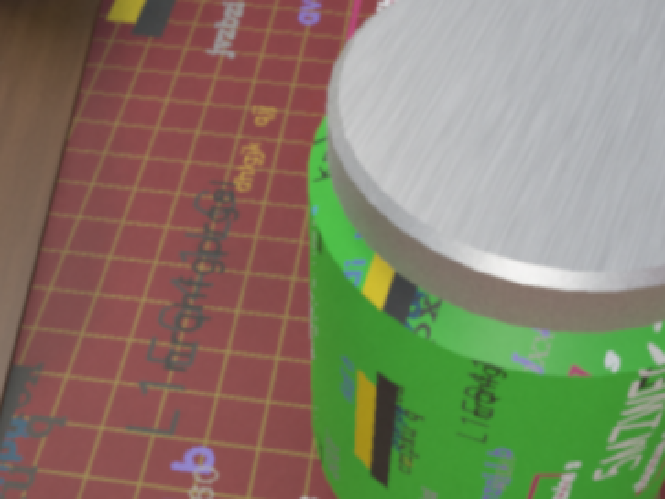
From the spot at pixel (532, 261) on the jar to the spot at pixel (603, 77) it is 4 cm.
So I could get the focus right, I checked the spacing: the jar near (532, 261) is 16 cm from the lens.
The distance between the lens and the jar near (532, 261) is 16 cm.
